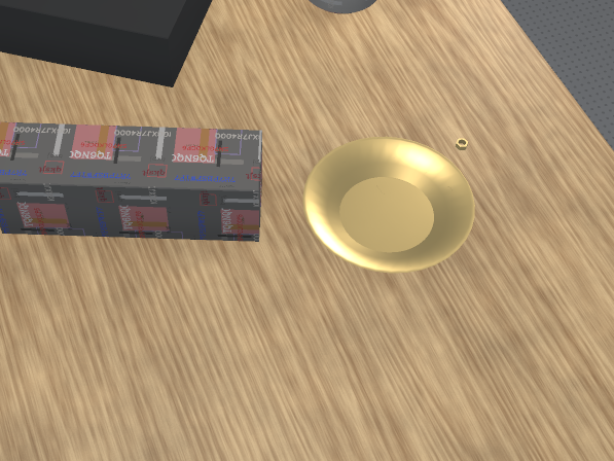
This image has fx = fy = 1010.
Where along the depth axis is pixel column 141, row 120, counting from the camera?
90.8 centimeters

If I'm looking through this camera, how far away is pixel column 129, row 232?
82.4 centimeters

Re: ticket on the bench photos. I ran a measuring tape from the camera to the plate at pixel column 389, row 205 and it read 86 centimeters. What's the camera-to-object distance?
86 centimeters

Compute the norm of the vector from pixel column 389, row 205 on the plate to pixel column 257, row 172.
13 centimeters

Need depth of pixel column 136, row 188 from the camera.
78.2 centimeters

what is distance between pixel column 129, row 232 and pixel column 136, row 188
5.9 centimeters

